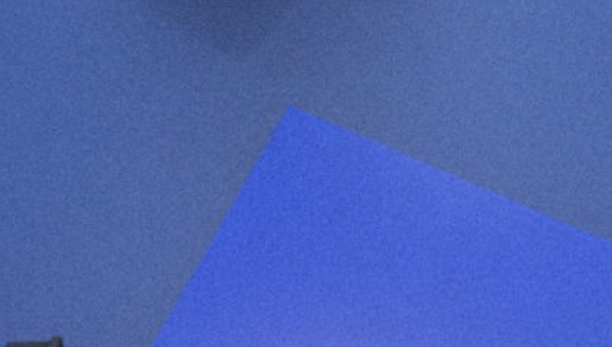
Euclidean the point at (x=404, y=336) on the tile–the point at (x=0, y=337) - 7 cm
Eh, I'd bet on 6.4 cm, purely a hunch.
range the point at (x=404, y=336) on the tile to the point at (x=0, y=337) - 7 cm
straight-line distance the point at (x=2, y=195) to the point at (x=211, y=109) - 4.2 cm
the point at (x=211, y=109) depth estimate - 18.5 cm
